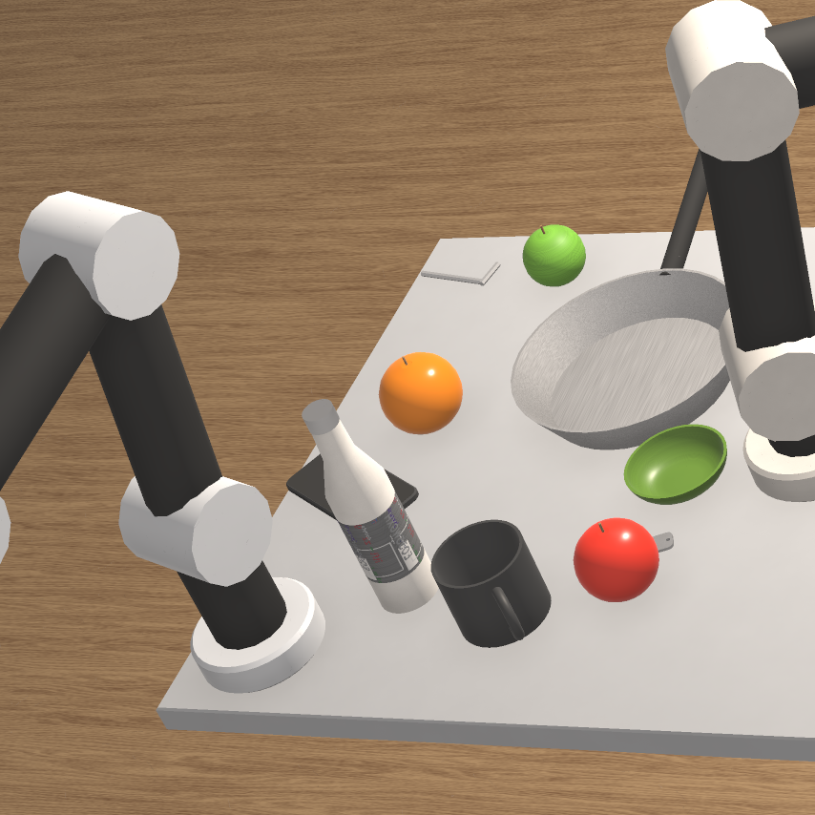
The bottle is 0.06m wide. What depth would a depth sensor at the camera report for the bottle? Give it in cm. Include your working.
Physical size = 6.0 cm (from the question)
Opposite edges: (337, 519), (394, 490)
Apparent size = √((394 - 337)² + (519 - 490)²) = 64 px
Focal length ≈ 3600 px
Distance from the camera = focal length · physical size / apparent size = 3600 · 6.0 / 64 = 337.5 cm
